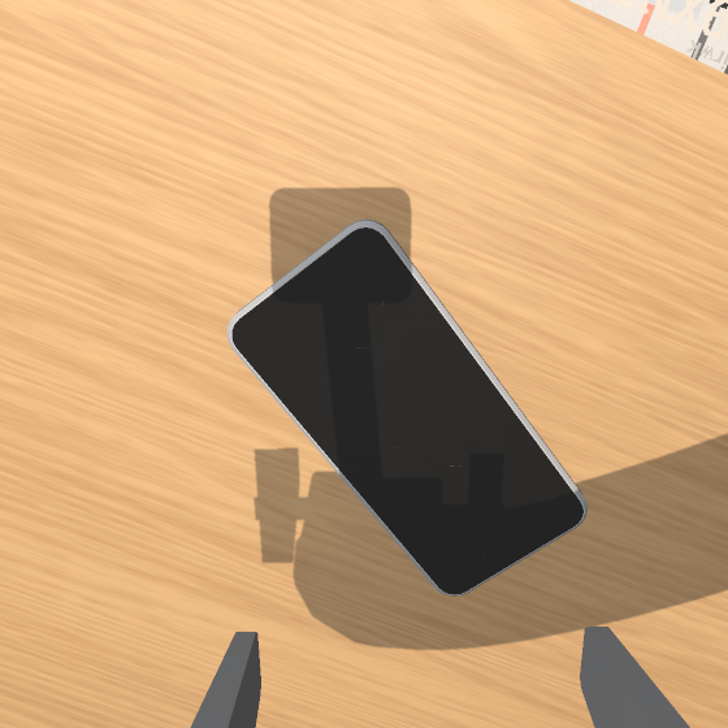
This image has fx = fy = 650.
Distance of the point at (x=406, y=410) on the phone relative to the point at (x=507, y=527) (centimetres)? 6.1cm
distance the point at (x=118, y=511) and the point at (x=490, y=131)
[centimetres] 19.9cm
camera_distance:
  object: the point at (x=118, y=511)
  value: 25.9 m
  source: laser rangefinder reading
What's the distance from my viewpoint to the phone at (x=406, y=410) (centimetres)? 23.3cm
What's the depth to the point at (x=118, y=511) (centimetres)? It looks closer to 25.9cm, so I'd double-check that 25.9 m.
